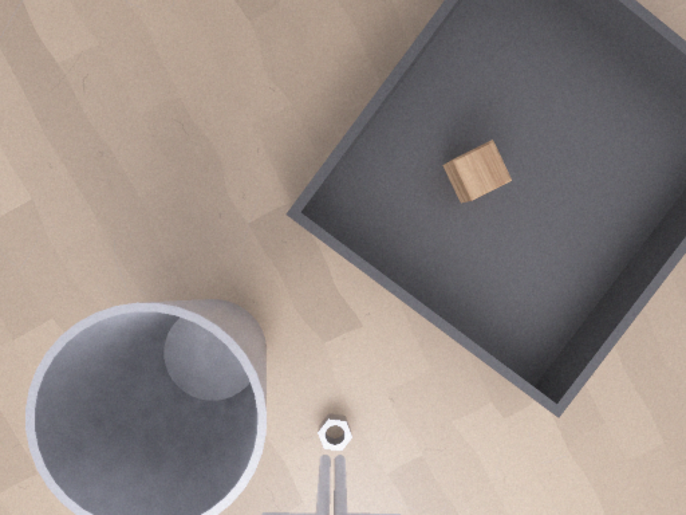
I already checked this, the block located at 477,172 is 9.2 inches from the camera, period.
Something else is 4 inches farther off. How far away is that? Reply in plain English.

Going by the figure you gave, it's 13.2 inches.

